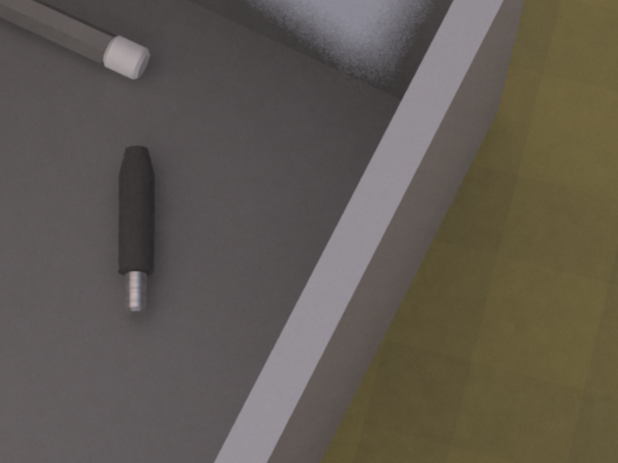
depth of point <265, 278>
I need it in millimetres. 693
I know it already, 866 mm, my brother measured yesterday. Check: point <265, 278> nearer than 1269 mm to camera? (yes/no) yes
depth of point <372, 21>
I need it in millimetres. 836
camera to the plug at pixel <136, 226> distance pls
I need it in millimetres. 859
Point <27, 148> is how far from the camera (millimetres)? 878
